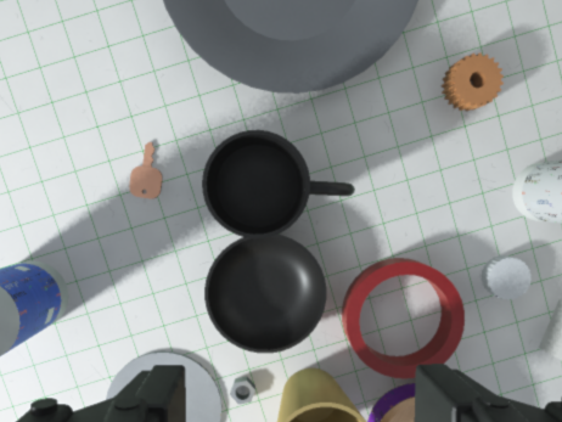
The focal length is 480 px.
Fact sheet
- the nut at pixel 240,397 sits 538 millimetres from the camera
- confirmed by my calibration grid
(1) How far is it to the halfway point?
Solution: 269 millimetres
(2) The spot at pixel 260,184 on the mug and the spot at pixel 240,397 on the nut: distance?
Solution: 245 millimetres
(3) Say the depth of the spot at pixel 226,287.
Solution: 531 millimetres
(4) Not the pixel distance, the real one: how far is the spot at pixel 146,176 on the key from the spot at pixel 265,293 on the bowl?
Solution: 186 millimetres
